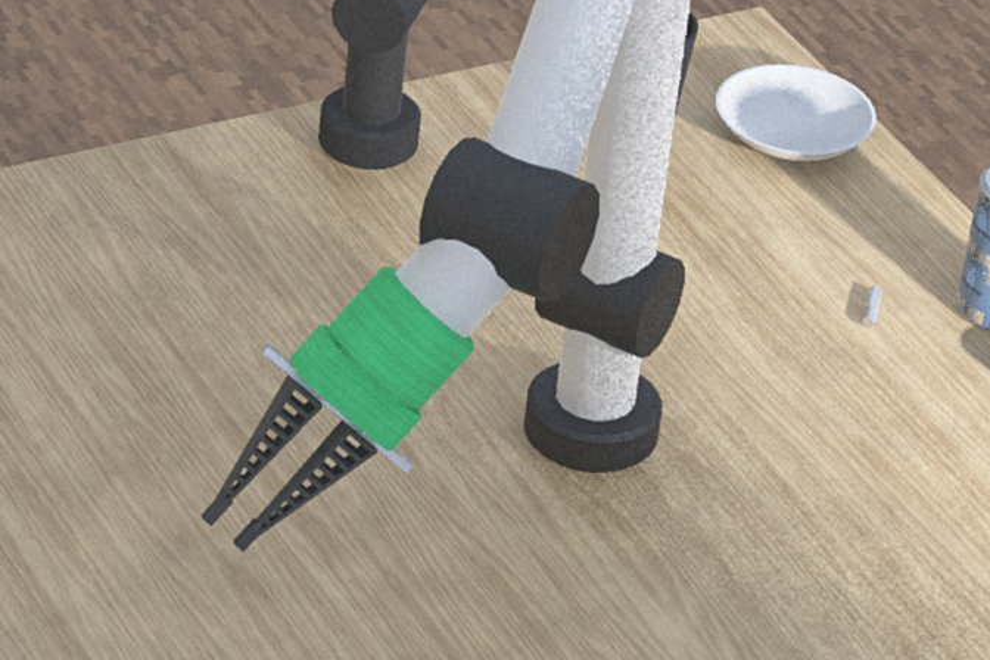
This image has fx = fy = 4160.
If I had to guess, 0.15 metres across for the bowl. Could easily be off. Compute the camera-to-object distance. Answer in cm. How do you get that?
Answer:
Physical size ~ 12.8 cm
Endpoints: (719, 112), (874, 112)
Size in pixels = 874 - 719 = 155 px
Depth = focal length * physical size / size in pixels = 4160 * 12.8 / 155 = 343.5 cm
